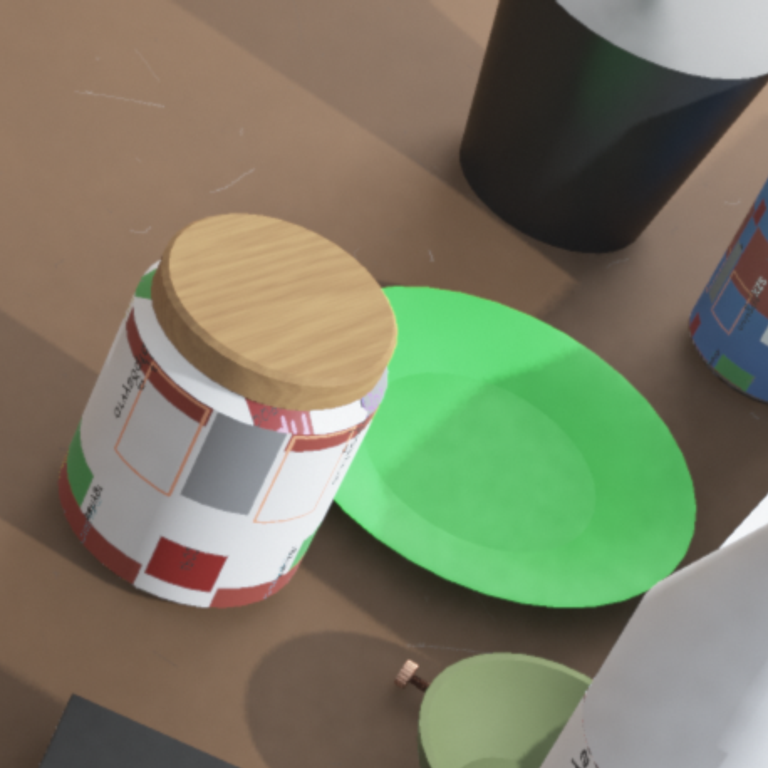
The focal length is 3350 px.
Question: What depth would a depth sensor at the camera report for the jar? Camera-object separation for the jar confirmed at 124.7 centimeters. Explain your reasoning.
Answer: Depth = 124.7 cm (your figure)
So the depth is 124.7 cm.
